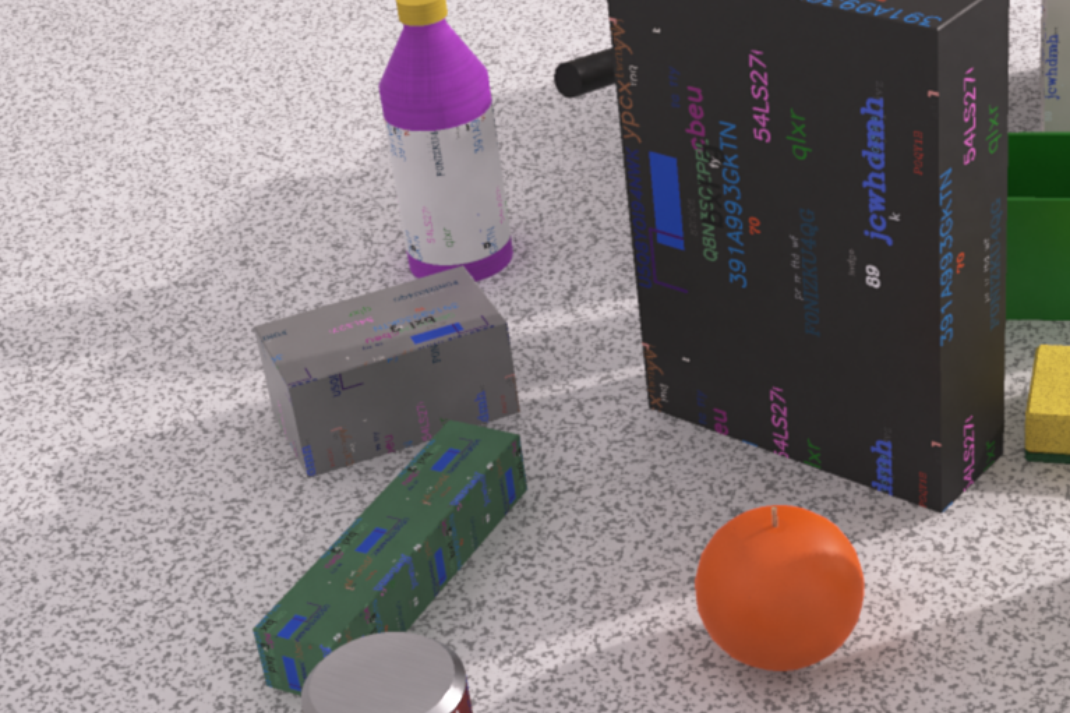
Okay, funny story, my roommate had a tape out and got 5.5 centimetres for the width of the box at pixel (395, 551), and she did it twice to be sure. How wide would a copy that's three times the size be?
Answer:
16.5 centimetres
